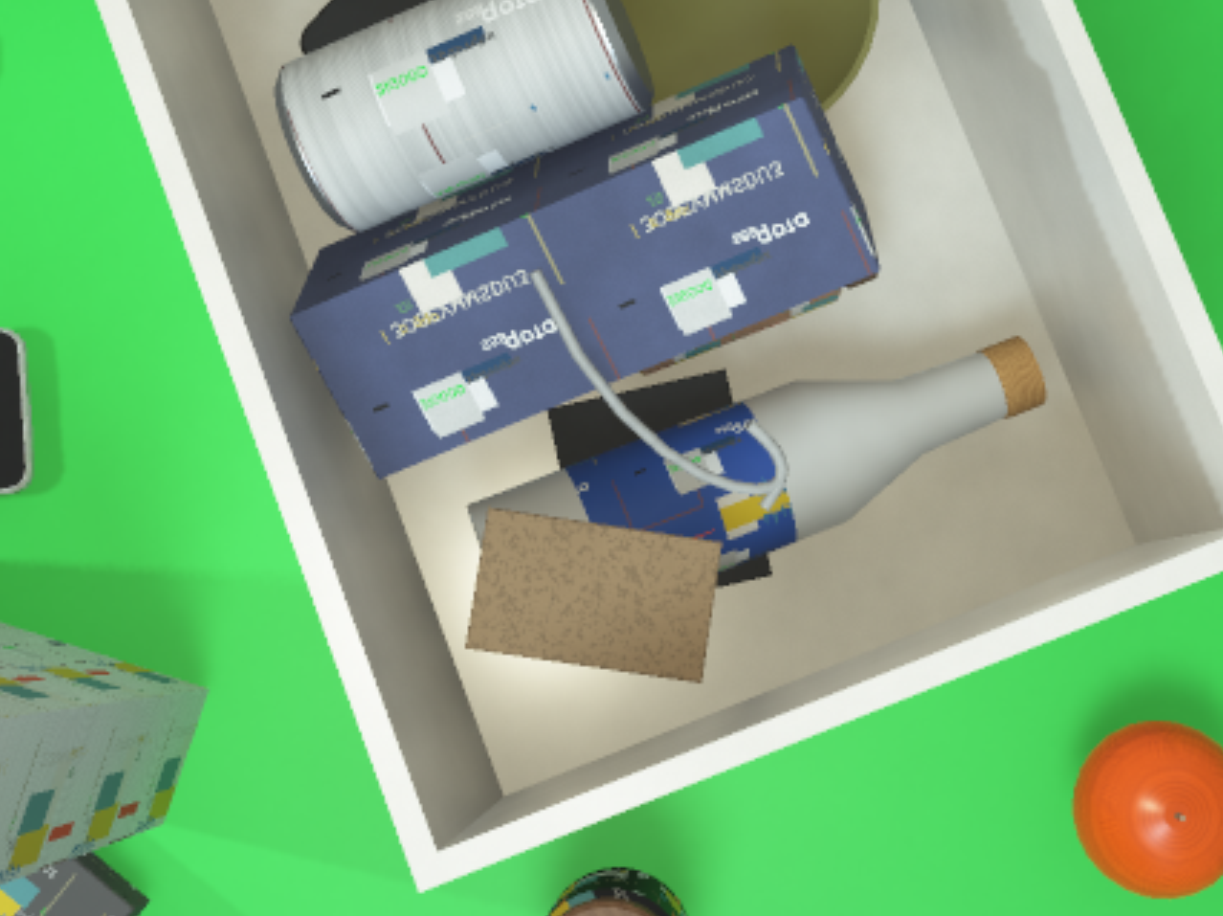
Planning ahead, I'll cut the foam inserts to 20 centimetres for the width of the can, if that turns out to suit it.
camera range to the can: 75.7 centimetres
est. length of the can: 12.6 centimetres
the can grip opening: 6.4 centimetres
